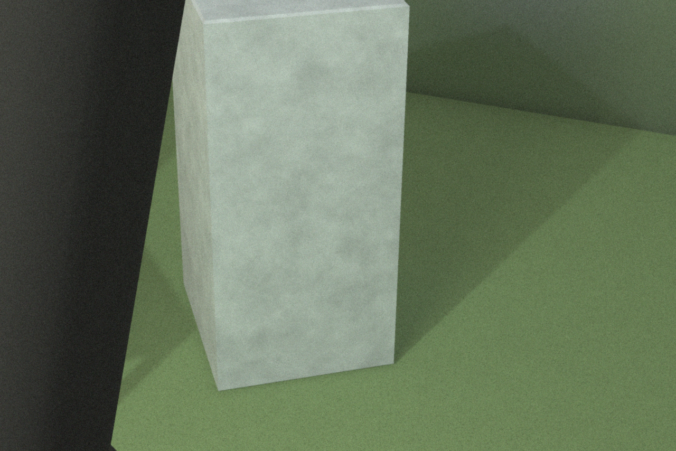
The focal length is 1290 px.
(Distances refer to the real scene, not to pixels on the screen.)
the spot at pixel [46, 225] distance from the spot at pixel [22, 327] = 1.6 inches
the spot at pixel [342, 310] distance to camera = 86 inches
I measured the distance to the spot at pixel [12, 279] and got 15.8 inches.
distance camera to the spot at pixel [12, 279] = 15.8 inches
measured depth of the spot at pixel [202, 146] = 79.3 inches
